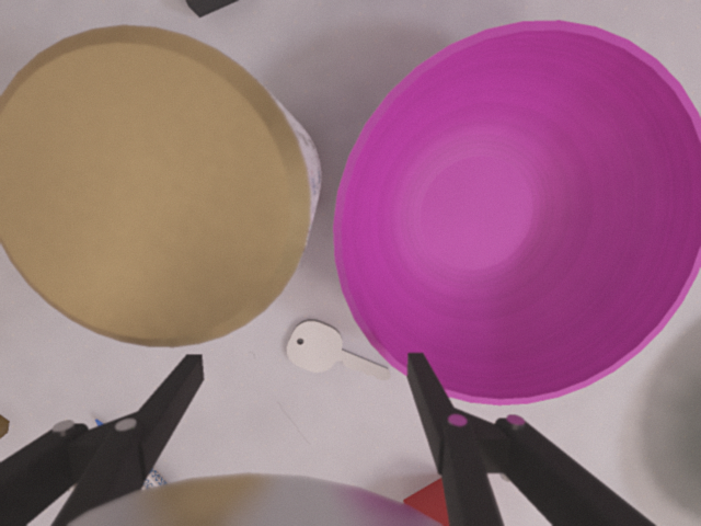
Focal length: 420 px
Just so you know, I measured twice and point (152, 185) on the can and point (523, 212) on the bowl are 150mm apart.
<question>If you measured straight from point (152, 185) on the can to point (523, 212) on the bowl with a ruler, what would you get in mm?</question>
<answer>150mm</answer>
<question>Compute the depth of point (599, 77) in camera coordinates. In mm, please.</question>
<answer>~134mm</answer>
